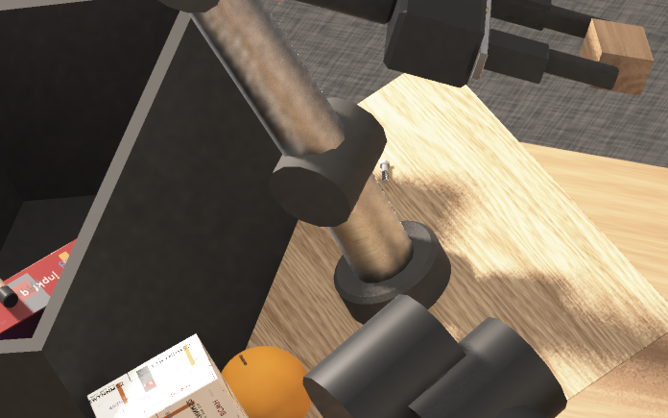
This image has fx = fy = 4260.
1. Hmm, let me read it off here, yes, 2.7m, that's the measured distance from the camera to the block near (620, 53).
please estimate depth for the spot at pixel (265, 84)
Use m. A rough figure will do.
2.9m from the camera.
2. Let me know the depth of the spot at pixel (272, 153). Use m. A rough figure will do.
The depth is 3.1m.
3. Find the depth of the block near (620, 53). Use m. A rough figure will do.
Based on your figure, 2.7m.
